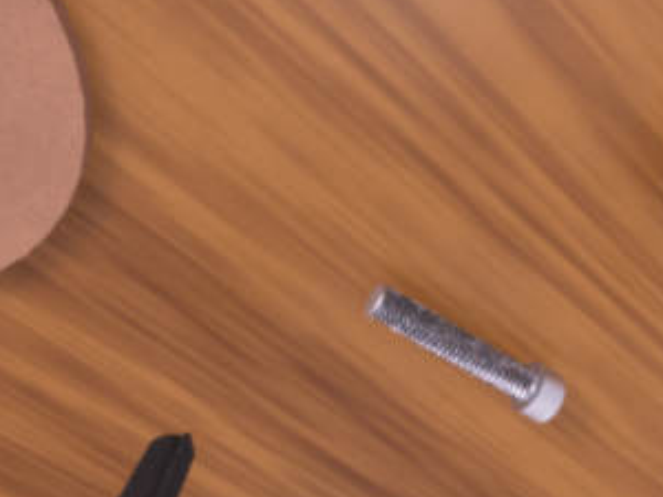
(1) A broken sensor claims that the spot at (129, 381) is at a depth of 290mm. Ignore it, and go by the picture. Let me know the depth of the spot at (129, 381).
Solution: 179mm.
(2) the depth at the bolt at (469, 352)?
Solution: 153mm.
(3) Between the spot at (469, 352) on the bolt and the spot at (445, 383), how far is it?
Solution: 20mm.
